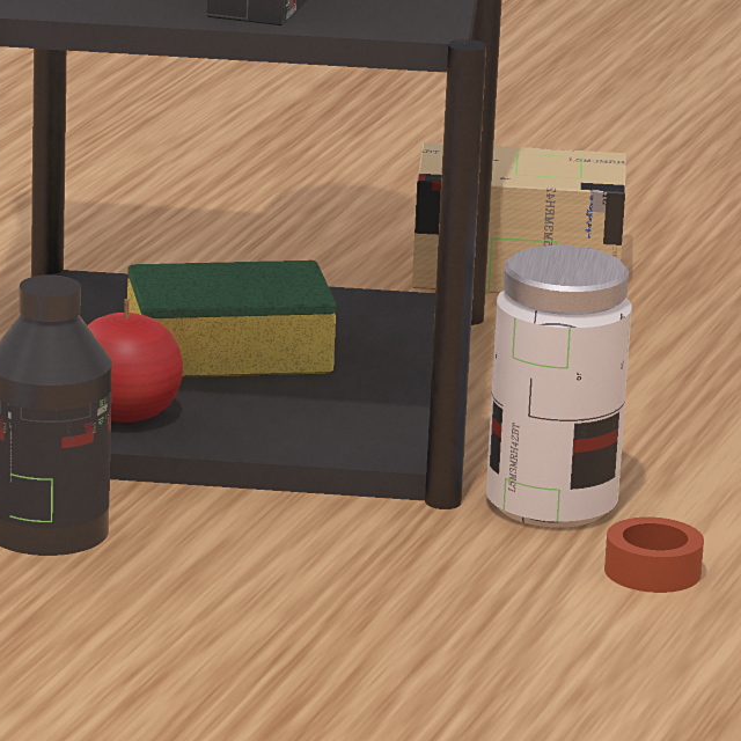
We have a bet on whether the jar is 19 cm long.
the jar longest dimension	14 cm.
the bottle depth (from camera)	200 cm.
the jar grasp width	7 cm.
